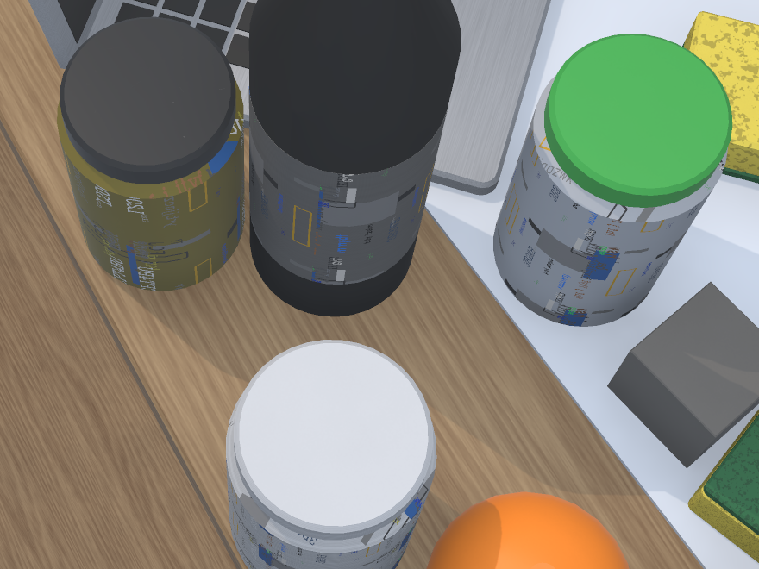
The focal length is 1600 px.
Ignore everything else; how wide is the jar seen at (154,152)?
0.07 m
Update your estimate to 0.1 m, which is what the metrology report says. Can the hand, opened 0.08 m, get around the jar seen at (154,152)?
no
